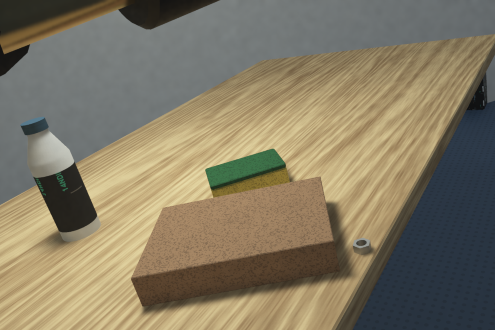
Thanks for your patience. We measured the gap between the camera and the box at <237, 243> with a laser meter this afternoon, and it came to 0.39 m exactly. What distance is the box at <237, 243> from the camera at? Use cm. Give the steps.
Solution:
Distance ~ 39.0 cm (given)
So the depth is 39.0 cm.
